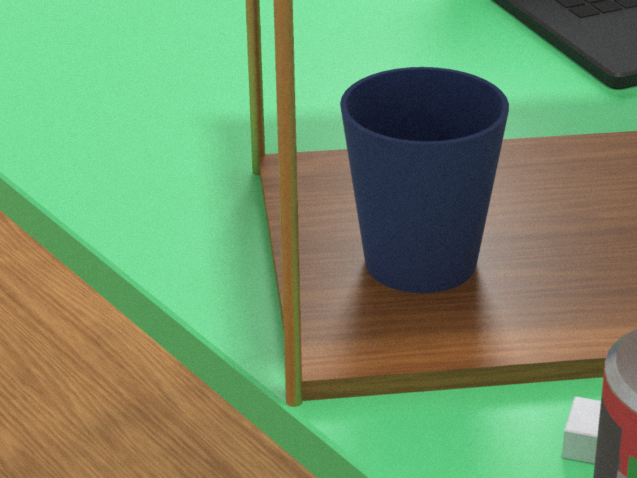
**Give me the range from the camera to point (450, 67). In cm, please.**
approx. 108.4 cm

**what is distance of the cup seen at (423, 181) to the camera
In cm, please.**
approx. 78.4 cm

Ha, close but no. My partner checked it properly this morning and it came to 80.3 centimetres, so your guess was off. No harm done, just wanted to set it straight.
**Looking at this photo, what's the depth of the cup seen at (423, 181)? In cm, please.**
80.3 cm

